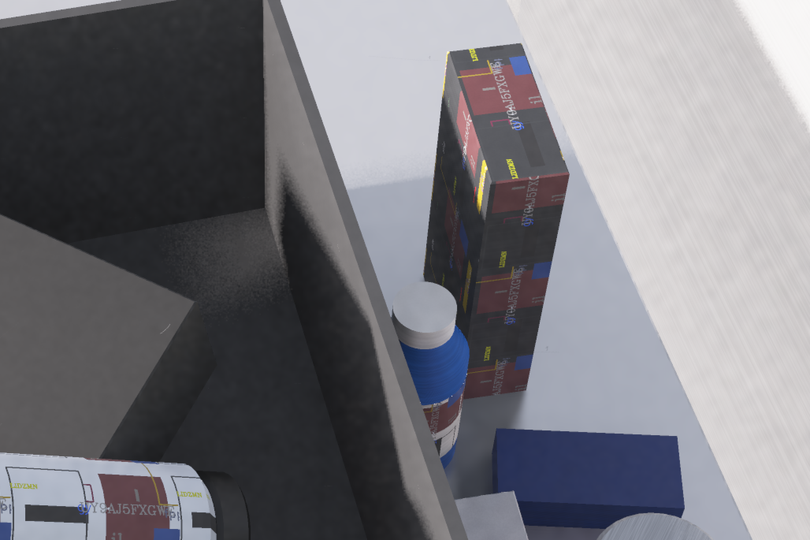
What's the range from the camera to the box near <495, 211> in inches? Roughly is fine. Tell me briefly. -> Approximately 31 inches.
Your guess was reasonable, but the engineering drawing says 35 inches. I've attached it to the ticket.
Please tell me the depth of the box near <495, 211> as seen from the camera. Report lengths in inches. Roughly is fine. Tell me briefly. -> You said it's 35 inches.
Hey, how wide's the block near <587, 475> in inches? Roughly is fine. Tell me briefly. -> 2 inches wide.
